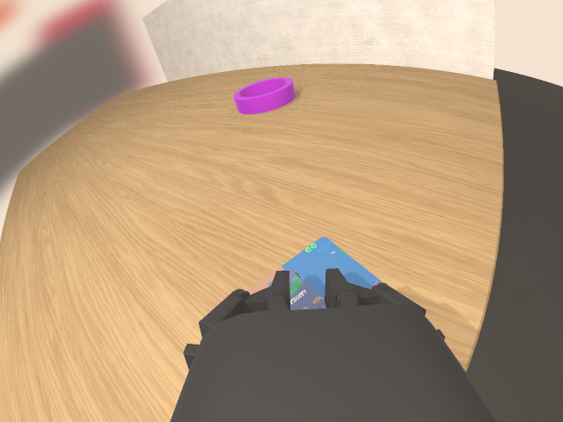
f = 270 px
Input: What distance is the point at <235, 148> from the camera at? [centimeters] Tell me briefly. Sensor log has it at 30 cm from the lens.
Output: The point at <235, 148> has a depth from the camera of 30 cm.
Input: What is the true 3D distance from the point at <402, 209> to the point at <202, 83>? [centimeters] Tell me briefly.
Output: Measured in 3D, the distance from the point at <402, 209> to the point at <202, 83> is 65.8 cm.
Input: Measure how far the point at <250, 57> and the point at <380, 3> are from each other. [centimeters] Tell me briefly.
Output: Taking depth into account, the point at <250, 57> and the point at <380, 3> are 58.3 cm apart.
